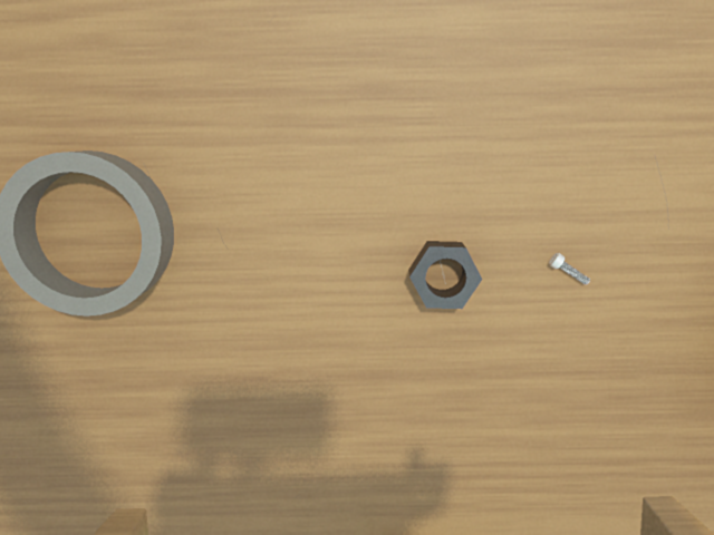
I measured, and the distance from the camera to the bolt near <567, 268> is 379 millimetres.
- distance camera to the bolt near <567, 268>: 379 millimetres.
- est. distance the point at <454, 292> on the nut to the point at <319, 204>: 101 millimetres.
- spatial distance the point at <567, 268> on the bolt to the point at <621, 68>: 124 millimetres.
